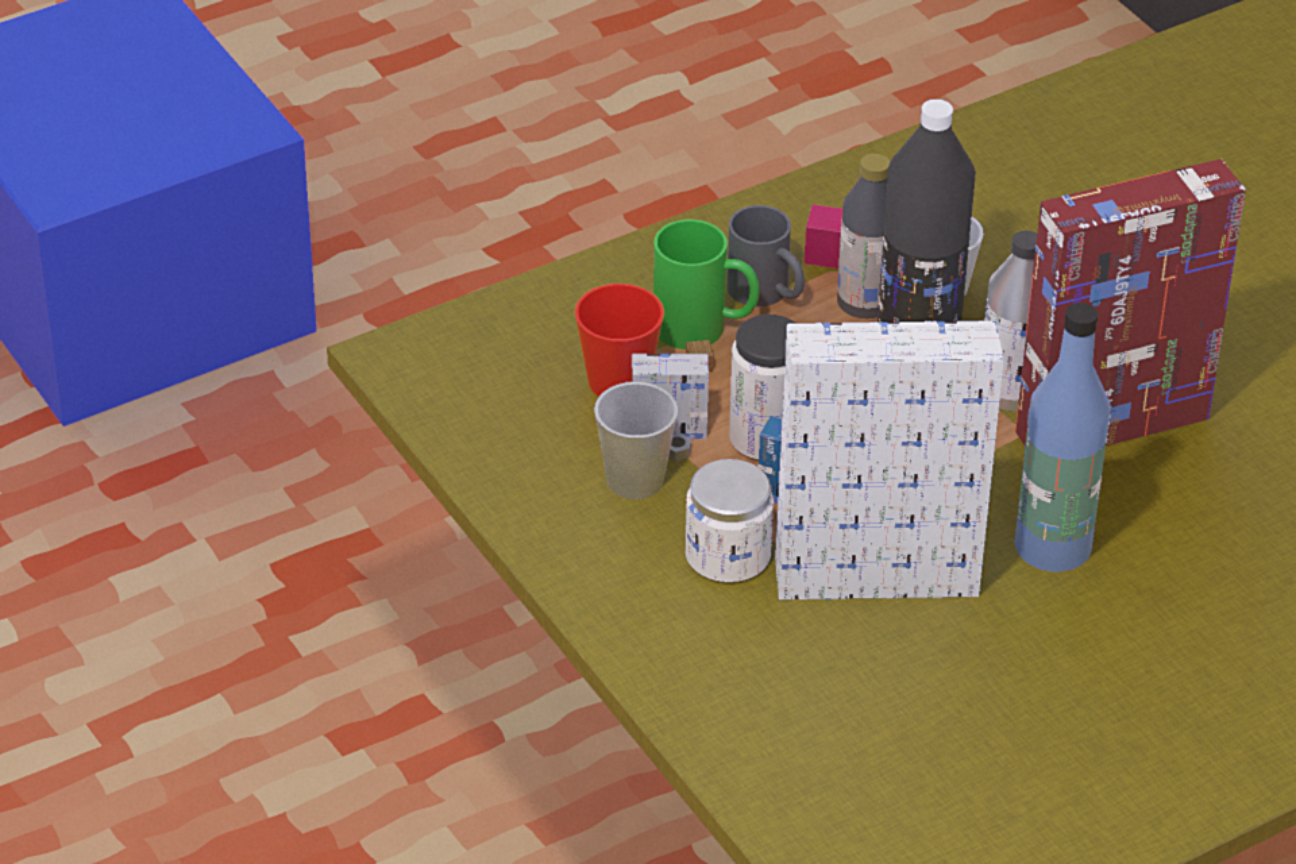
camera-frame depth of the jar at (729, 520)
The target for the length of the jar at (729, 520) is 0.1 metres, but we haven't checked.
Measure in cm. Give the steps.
Physical size ≈ 11.8 cm
Edges: (729, 459), (729, 581)
Size in pixels = 581 − 459 = 122 px
Focal length ≈ 3570 px
Depth = focal length × physical size ÷ size in pixels = 3570 × 11.8 ÷ 122 = 345.3 cm
